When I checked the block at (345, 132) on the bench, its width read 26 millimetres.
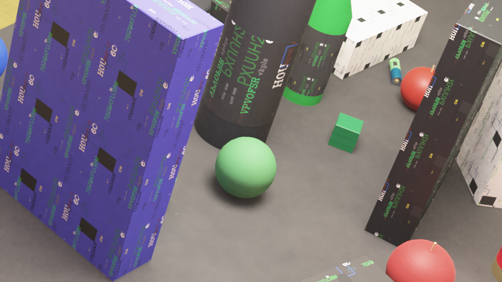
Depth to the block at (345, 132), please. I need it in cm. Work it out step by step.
Actual size = 2.6 cm (from the question)
Opposite edges: (334, 128), (357, 137)
Size in the image = sqrt((357 - 334)^2 + (137 - 128)^2) = 25 px
Focal length: about 1150 px
Distance from the camera = focal length * actual size / size in the image = 1150 * 2.6 / 25 = 119.6 cm
